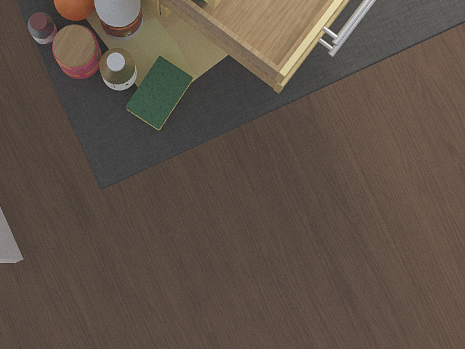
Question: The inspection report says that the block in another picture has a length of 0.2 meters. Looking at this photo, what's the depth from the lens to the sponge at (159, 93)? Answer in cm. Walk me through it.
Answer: Actual size ≈ 11.1 cm
Edge pixels: (141, 119), (176, 67)
Apparent size = √((176 − 141)² + (119 − 67)²) = 63 px
Focal length ≈ 1410 px
Depth = focal length × actual size / apparent size = 1410 × 11.1 / 63 = 248.4 cm
